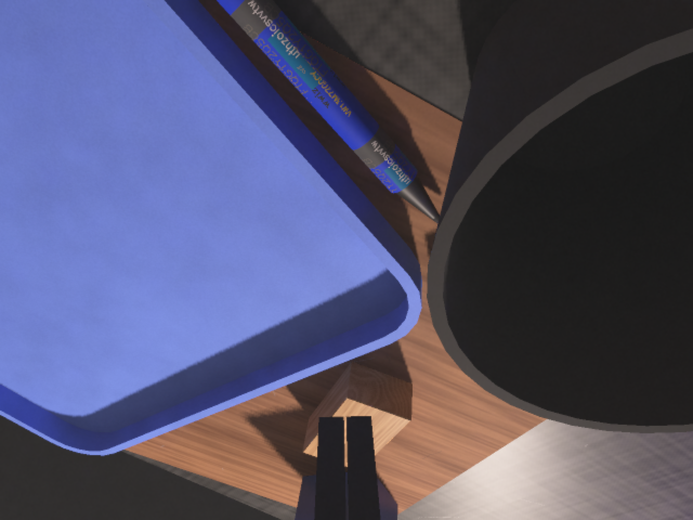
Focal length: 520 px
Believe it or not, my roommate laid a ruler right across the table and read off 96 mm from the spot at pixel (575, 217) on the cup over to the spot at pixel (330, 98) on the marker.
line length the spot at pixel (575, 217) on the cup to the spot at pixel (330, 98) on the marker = 96 mm
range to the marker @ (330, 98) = 181 mm
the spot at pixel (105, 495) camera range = 2566 mm
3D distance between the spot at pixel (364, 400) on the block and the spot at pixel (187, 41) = 197 mm
